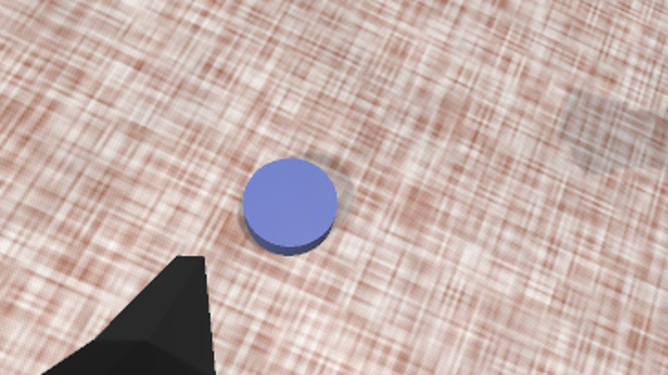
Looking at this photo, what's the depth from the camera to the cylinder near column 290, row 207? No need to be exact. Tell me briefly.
It's about 37 cm away.
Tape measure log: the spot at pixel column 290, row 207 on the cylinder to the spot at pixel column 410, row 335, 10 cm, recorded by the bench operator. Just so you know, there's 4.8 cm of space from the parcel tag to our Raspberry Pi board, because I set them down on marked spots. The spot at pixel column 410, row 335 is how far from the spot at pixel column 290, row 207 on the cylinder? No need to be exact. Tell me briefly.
It comes to 10 cm.
